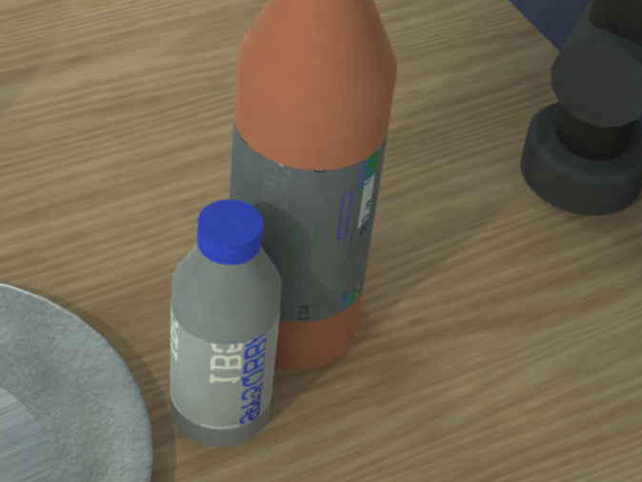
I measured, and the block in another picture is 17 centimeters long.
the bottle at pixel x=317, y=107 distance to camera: 63 centimeters.
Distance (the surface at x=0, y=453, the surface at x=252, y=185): 19 centimeters.
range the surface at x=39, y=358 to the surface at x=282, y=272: 14 centimeters.
